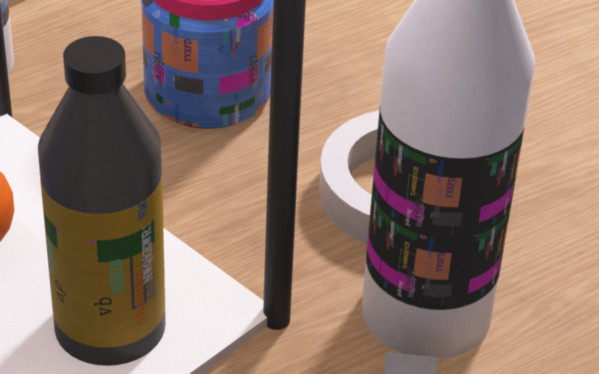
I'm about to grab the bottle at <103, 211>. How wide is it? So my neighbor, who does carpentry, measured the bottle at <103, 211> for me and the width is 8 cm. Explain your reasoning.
True size ≈ 8.0 cm (given)
Answer: 8.0 cm
